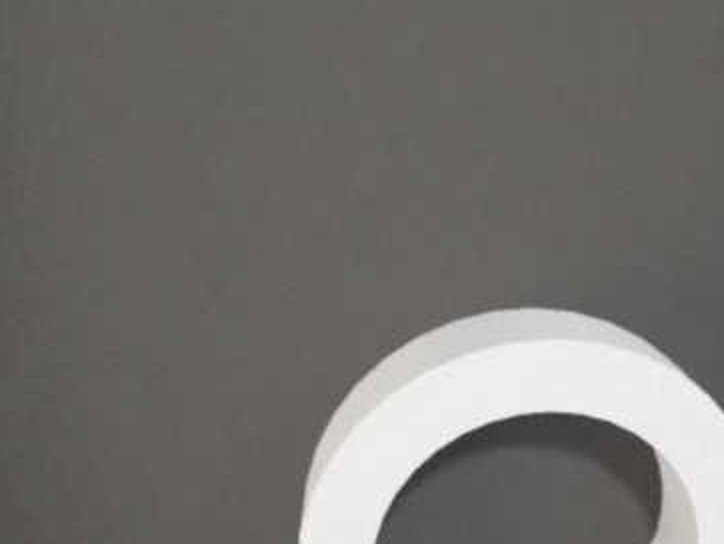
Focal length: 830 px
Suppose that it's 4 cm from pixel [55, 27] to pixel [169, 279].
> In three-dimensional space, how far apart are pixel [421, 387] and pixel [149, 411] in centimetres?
5 cm
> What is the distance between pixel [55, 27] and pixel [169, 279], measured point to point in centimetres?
Straight line: 4 cm.
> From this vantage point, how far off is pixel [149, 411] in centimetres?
The camera is 15 cm from pixel [149, 411].
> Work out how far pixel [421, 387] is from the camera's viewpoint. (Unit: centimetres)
Depth: 13 cm.
